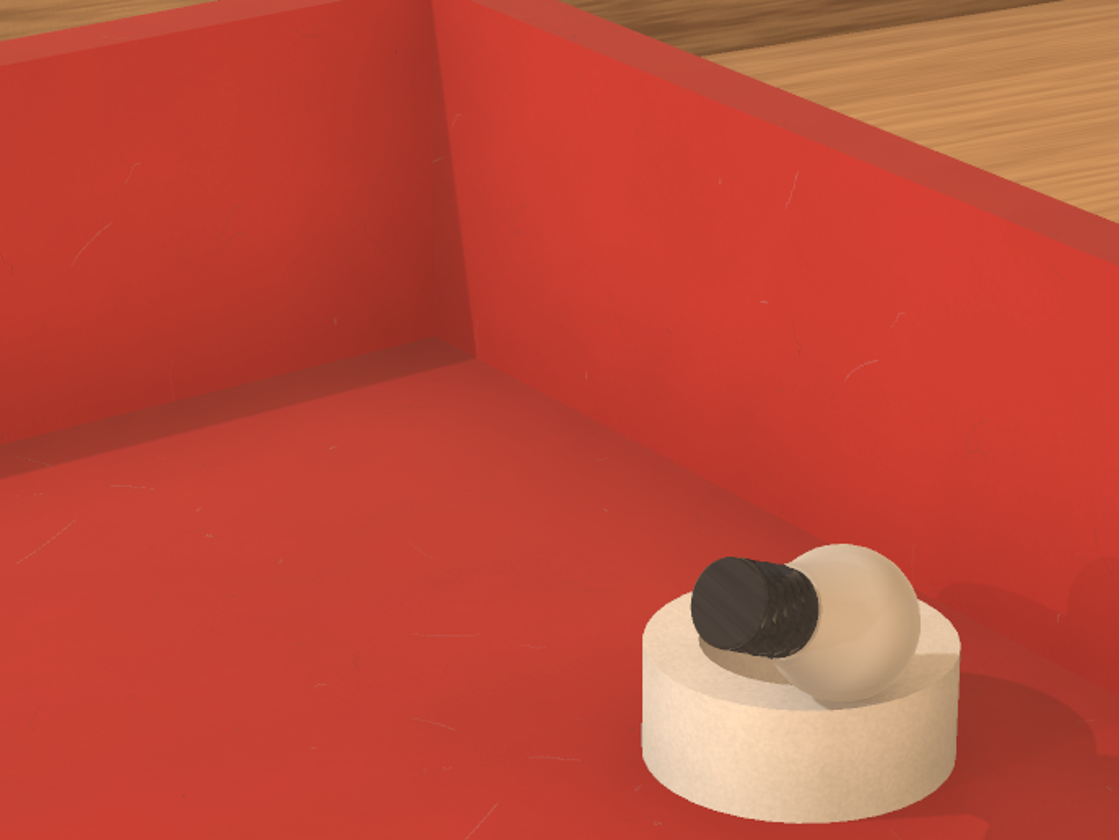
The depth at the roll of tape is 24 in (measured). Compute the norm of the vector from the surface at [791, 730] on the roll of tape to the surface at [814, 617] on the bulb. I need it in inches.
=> ~1 in
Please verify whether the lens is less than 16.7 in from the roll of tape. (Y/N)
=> N
